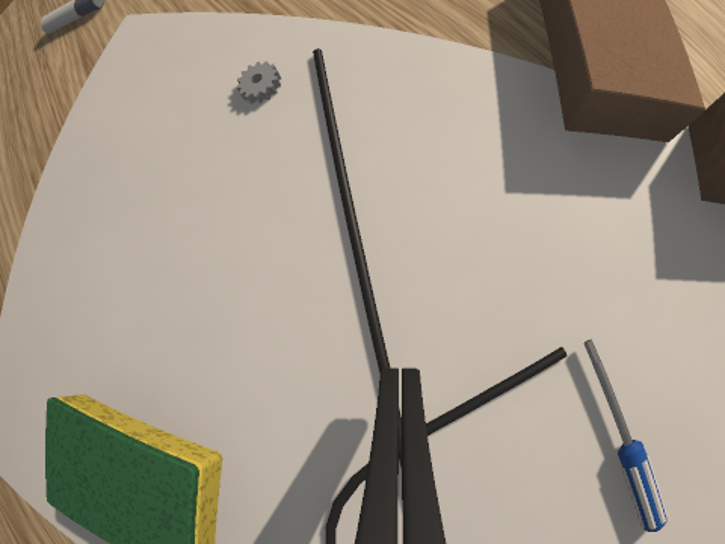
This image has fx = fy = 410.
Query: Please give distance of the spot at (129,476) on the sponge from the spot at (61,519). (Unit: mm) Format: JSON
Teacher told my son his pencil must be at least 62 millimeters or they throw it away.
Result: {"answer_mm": 116}
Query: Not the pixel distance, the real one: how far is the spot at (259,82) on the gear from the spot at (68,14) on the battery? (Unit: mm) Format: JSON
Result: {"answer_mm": 229}
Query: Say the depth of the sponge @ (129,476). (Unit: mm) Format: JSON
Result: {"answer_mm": 152}
